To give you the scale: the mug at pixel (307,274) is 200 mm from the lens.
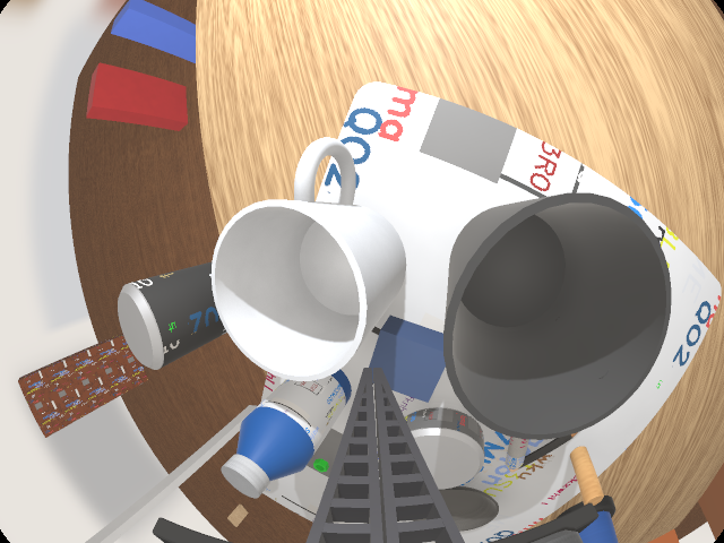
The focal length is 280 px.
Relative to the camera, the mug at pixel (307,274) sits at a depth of 200 mm.
